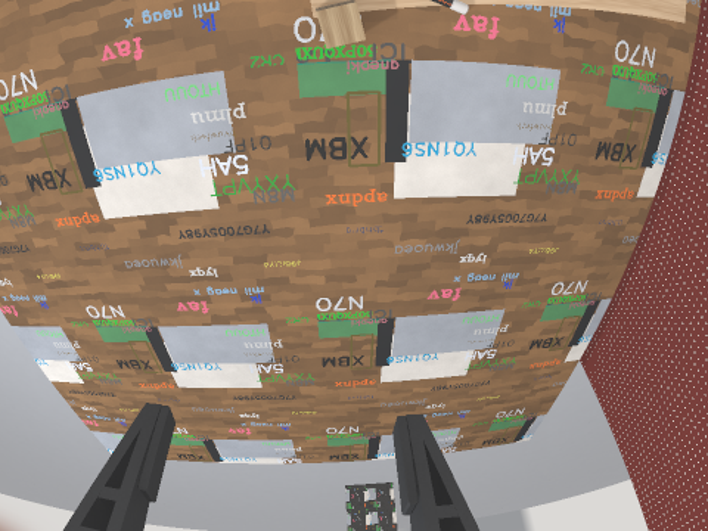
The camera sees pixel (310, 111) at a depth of 0.32 meters.
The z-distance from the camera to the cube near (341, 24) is 0.25 meters.
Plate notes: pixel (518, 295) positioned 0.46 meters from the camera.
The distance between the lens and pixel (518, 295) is 0.46 meters.
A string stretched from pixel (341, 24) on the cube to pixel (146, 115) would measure 0.17 meters.
